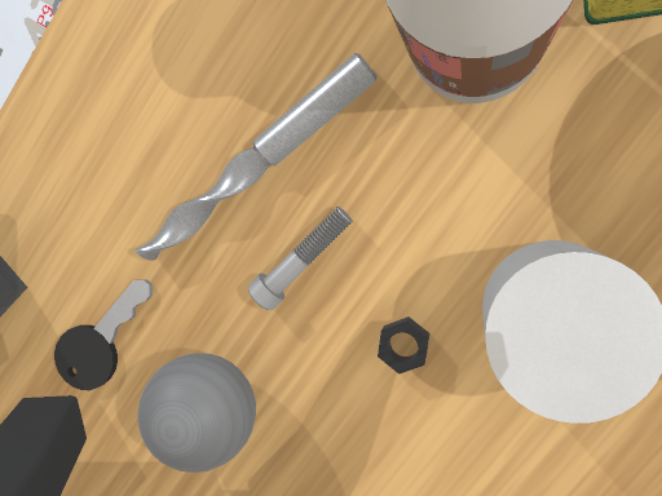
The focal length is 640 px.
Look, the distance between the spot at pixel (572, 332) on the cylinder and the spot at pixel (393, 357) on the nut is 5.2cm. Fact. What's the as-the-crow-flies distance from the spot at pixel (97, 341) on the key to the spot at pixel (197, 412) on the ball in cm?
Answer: 5.2cm
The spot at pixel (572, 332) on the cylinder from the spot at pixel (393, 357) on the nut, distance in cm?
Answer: 5.2cm
